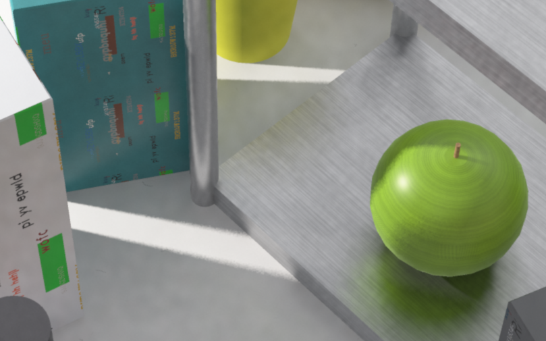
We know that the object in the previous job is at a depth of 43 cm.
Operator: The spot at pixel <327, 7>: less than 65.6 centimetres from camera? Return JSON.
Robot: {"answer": false}
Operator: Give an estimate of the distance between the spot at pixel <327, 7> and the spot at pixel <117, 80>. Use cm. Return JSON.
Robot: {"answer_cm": 19.7}
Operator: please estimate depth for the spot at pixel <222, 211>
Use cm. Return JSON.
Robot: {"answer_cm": 96.2}
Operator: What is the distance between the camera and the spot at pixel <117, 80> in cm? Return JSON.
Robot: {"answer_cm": 89.4}
